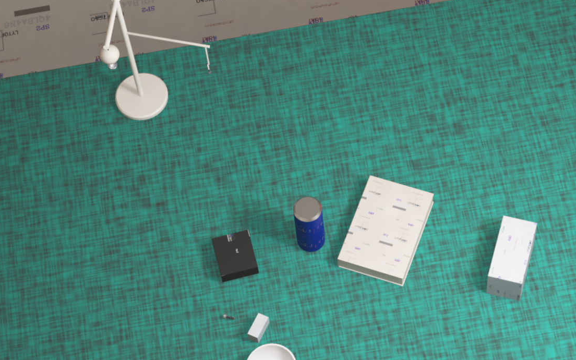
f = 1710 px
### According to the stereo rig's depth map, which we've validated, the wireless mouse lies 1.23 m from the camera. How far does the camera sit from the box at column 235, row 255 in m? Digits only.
3.19

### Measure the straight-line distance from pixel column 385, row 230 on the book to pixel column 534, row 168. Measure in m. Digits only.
0.32

